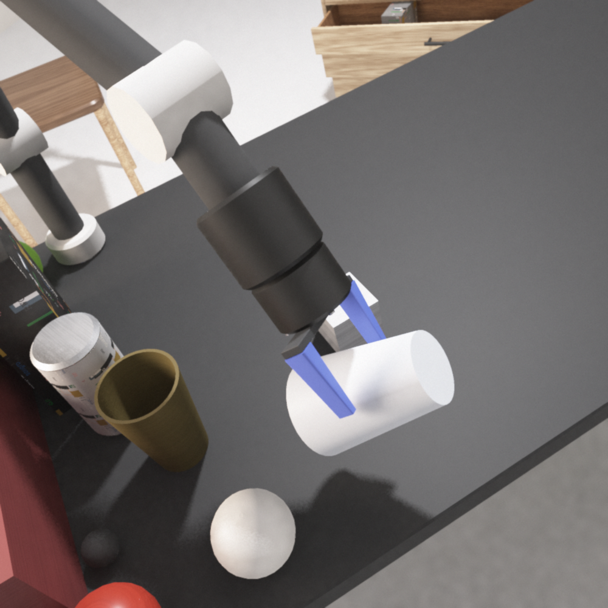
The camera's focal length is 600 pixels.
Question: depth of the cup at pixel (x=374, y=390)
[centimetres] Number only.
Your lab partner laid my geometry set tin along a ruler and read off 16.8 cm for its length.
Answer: 41

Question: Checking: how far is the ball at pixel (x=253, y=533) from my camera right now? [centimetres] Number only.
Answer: 44.6

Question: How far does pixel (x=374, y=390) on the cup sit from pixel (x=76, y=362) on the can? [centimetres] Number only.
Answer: 26.9

